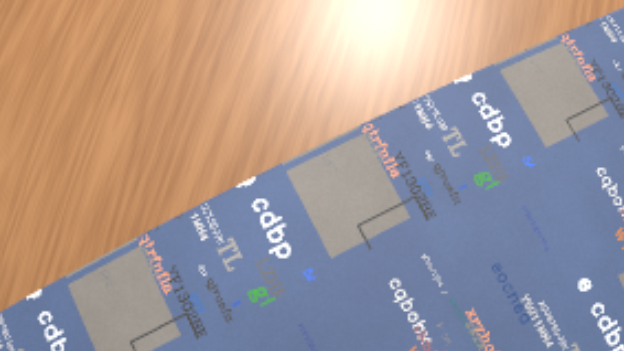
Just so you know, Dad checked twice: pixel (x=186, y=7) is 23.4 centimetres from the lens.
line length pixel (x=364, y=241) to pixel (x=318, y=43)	8.4 centimetres.
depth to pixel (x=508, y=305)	17.3 centimetres.
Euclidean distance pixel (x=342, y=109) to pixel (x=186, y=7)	7.3 centimetres.
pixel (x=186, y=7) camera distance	23.4 centimetres.
